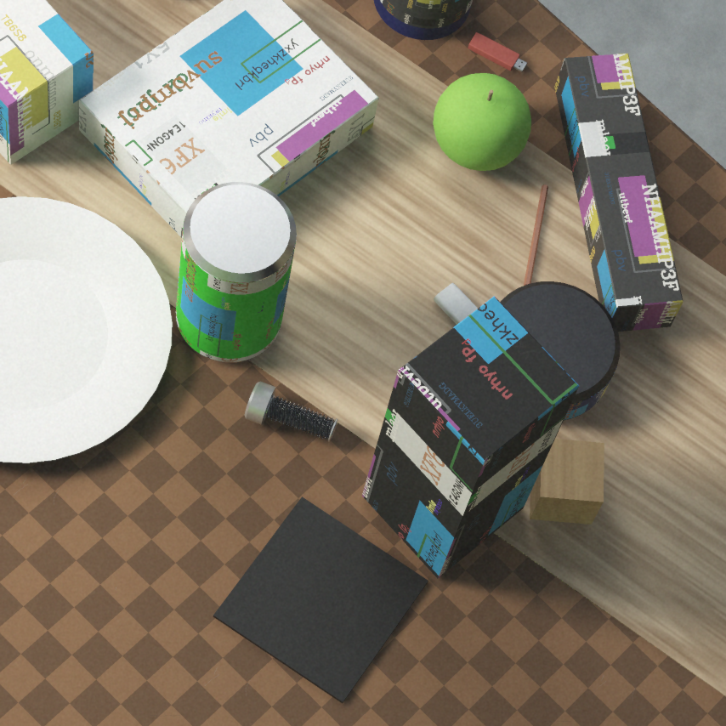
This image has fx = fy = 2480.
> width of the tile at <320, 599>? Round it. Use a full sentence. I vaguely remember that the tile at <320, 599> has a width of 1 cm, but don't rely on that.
For the tile at <320, 599>, the width is 9 cm.
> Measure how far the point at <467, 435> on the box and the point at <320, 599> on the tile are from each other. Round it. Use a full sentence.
From the point at <467, 435> on the box to the point at <320, 599> on the tile it is 20 cm.
